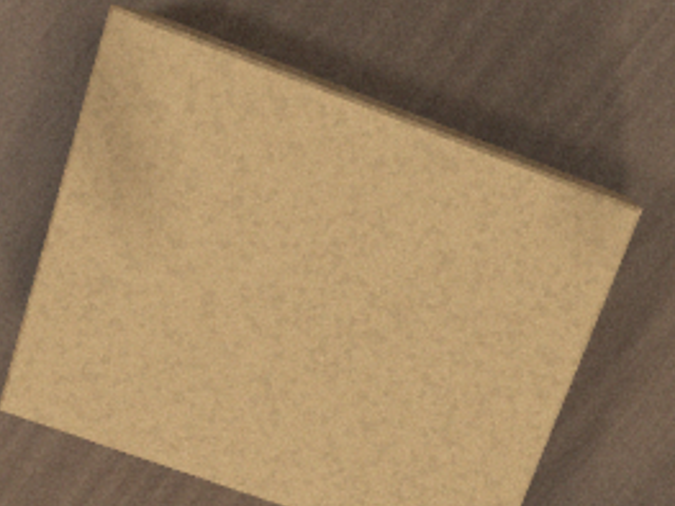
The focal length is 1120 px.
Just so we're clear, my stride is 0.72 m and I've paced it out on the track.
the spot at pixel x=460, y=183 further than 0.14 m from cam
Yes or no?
Yes.
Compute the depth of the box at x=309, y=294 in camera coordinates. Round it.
About 0.2 m from the camera.
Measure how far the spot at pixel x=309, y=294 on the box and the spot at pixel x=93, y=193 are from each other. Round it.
Close to 0.04 m.
